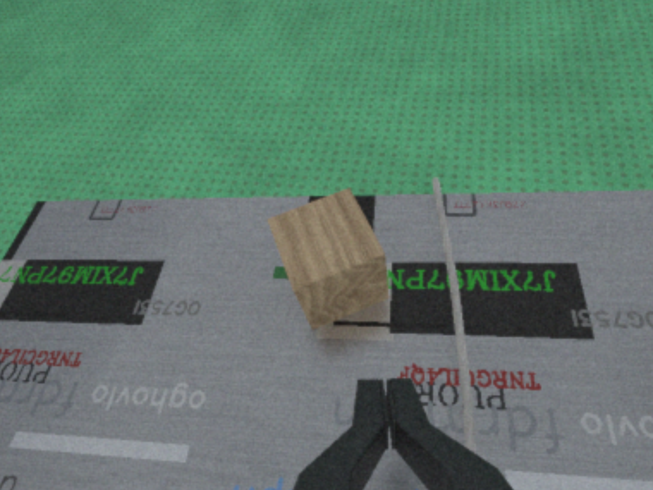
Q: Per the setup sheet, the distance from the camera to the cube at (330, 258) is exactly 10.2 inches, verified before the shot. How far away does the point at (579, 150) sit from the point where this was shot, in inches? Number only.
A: 13.9
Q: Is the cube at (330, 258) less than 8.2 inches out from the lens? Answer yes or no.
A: No
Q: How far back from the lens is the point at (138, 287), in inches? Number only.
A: 13.6
